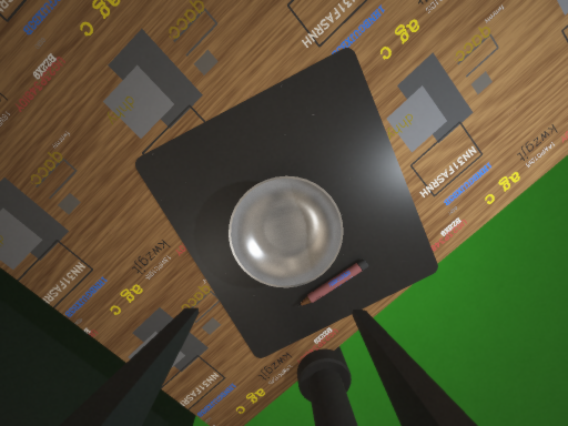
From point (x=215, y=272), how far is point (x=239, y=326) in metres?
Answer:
That's roughly 0.101 metres.
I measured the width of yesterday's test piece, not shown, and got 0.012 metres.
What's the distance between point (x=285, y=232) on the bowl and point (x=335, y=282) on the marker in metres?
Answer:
Estimated: 0.11 metres.
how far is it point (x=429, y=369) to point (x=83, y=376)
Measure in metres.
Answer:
1.624 metres or so.
